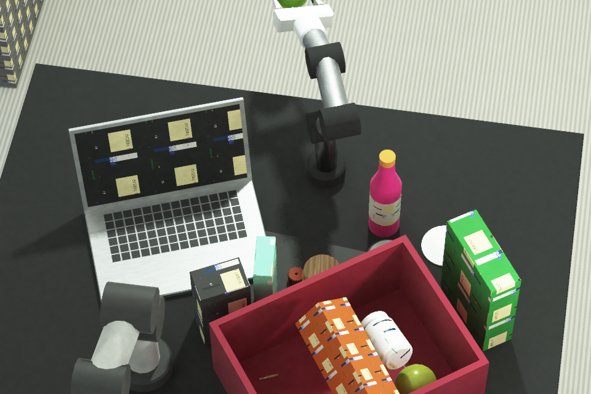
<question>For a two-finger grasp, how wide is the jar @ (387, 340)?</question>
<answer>Approximately 0.06 metres.</answer>
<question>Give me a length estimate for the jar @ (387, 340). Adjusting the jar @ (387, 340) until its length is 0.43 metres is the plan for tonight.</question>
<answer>Approximately 0.11 metres.</answer>
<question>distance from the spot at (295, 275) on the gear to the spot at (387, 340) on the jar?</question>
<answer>Approximately 0.3 metres.</answer>
